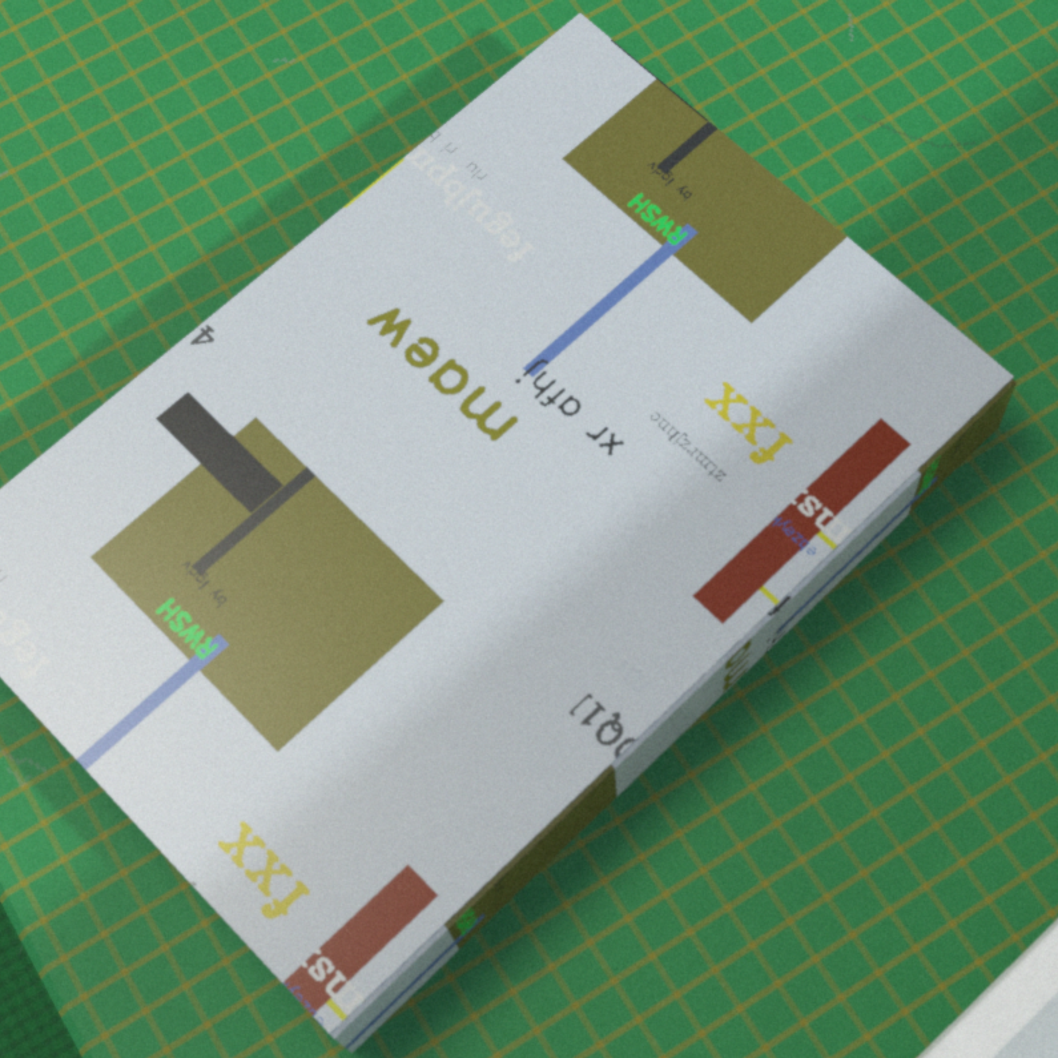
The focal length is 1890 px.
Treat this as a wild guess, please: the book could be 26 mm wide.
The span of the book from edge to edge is 124 mm.
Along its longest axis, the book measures 178 mm.
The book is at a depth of 360 mm.
